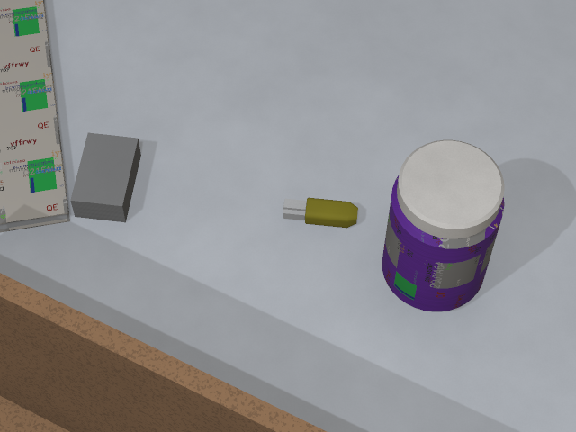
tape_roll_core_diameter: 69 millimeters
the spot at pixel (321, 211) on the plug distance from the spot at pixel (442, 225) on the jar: 131 millimeters.
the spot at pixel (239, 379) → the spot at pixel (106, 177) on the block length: 165 millimeters.
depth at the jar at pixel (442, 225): 711 millimeters.
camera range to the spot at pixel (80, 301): 804 millimeters.
